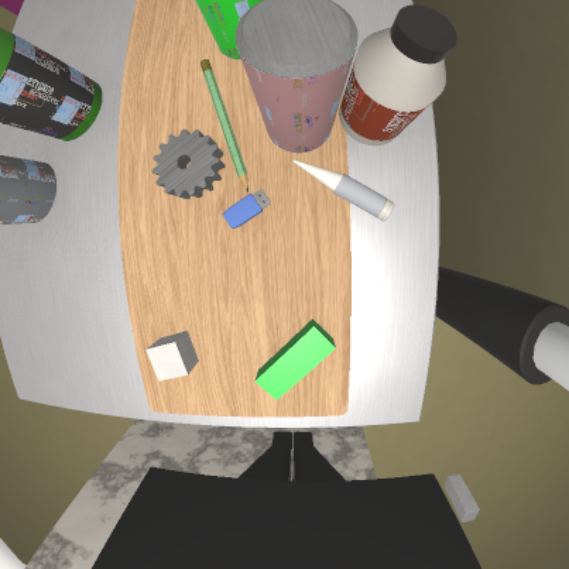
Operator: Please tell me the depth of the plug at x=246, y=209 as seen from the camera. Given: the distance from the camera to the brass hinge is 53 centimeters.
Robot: Relative to the camera, the plug at x=246, y=209 sits at a depth of 23.5 centimeters.
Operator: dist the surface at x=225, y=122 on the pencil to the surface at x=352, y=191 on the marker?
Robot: Between the surface at x=225, y=122 on the pencil and the surface at x=352, y=191 on the marker, the distance is 11.7 centimeters.
